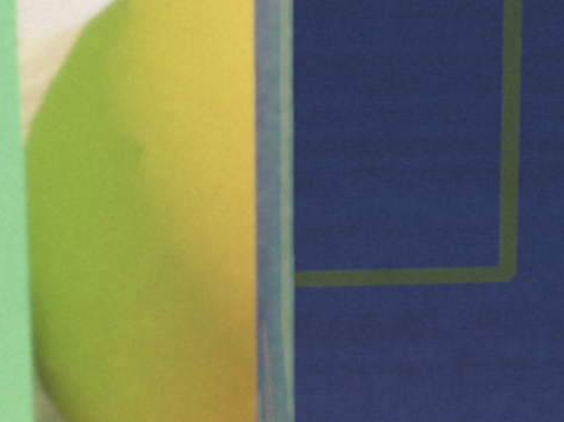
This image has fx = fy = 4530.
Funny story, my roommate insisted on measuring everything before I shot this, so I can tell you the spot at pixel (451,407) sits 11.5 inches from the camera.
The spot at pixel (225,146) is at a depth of 18.4 inches.
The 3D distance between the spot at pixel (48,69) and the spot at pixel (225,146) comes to 6.4 inches.
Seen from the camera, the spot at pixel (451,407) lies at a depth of 11.5 inches.
